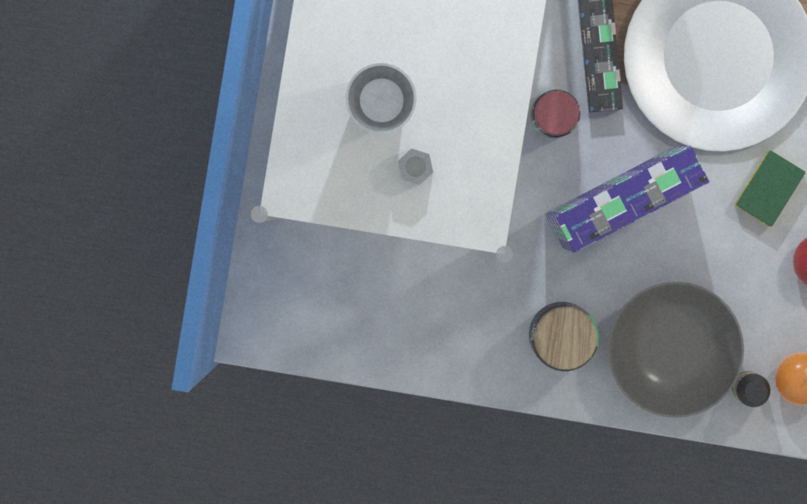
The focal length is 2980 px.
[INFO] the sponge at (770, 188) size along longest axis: 0.09 meters
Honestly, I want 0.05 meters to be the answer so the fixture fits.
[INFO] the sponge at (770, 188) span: 0.09 meters
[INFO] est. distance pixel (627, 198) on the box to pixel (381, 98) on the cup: 0.38 meters
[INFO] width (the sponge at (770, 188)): 0.06 meters
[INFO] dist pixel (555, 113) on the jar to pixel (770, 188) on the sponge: 0.32 meters
